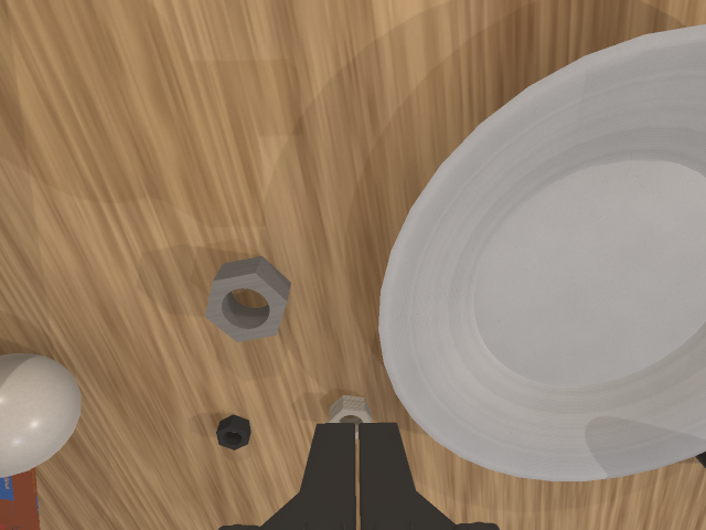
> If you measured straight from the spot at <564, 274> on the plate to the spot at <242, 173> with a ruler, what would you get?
about 11.9 centimetres
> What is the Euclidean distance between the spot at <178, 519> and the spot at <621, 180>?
about 25.1 centimetres
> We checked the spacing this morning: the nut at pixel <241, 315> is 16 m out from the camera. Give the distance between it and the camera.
I think there's been a mix-up: it looks like 15.7 centimetres, not 16 m.
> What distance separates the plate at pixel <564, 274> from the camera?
about 15.5 centimetres
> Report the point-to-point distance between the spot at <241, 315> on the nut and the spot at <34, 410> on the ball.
about 7.4 centimetres
